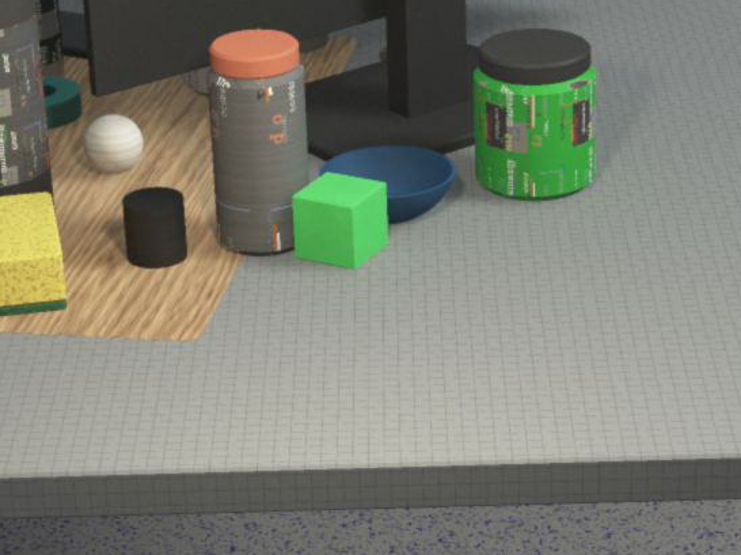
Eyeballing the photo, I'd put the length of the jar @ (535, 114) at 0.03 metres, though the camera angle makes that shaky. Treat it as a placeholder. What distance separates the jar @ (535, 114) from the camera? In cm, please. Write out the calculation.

Physical size ≈ 11.9 cm
Edge pixels: (534, 29), (534, 200)
Apparent size = 200 - 29 = 171 px
Focal length ≈ 2580 px
Depth = focal length · physical size / apparent size = 2580 · 11.9 / 171 = 179.5 cm
